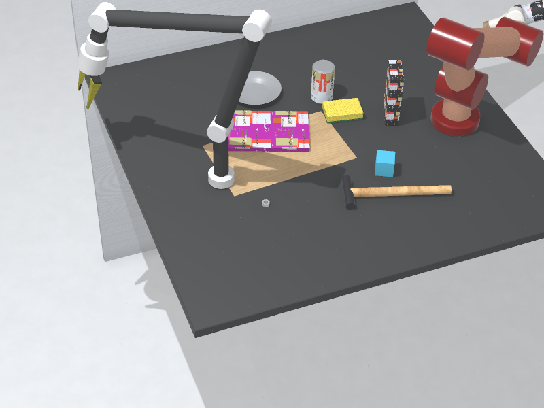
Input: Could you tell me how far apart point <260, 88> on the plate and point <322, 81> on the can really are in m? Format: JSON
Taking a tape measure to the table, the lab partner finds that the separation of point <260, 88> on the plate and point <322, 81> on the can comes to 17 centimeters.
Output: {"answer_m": 0.17}
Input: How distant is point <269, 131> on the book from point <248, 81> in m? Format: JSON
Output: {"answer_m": 0.2}
